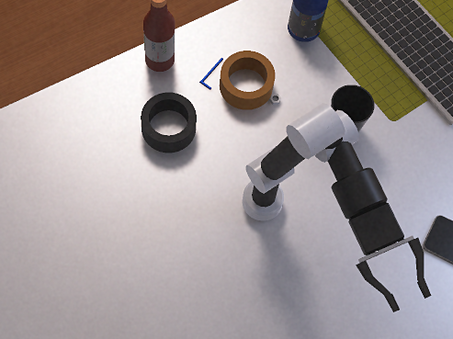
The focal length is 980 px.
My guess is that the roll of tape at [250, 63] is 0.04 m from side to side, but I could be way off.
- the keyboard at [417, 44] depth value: 1.96 m.
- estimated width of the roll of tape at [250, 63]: 0.1 m.
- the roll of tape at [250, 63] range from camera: 1.93 m.
